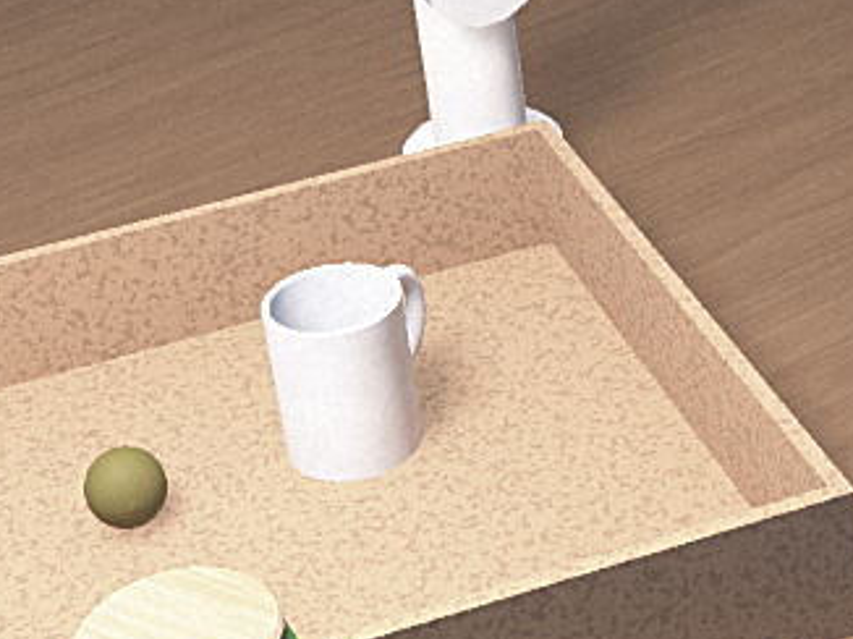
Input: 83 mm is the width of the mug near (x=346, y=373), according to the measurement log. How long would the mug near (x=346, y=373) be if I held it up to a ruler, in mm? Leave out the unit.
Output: 132
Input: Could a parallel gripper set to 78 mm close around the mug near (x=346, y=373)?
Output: no
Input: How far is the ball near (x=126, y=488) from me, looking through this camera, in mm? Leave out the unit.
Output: 1487
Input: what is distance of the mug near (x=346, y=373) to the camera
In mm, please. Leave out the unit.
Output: 1502
